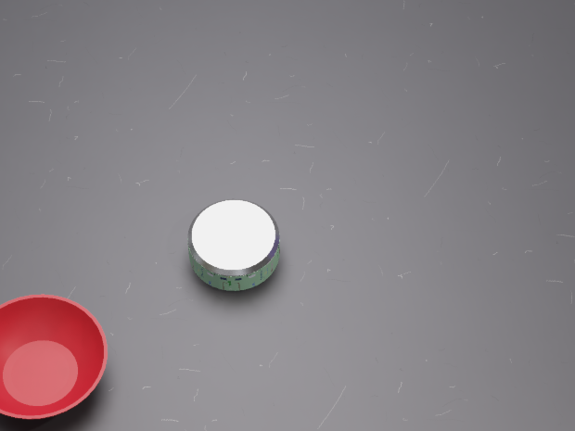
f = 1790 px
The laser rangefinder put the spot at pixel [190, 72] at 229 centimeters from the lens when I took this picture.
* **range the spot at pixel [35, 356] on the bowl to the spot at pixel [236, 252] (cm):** 26
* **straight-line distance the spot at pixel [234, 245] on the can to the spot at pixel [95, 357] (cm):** 21
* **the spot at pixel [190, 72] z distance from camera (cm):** 229
